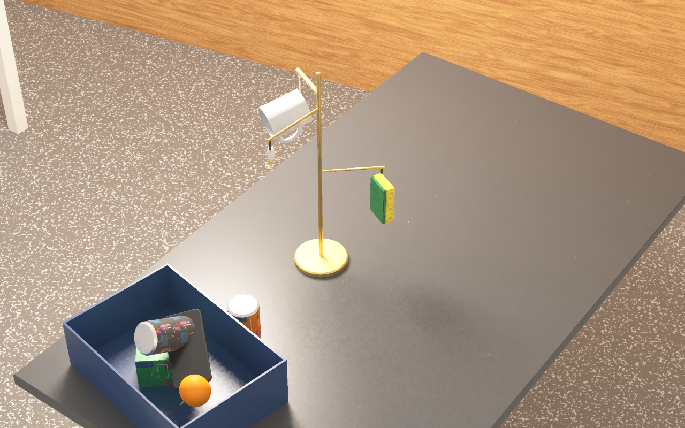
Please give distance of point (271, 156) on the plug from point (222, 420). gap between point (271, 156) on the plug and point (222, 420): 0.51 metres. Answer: 0.51 metres
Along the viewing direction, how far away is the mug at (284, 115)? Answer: approximately 2.61 metres
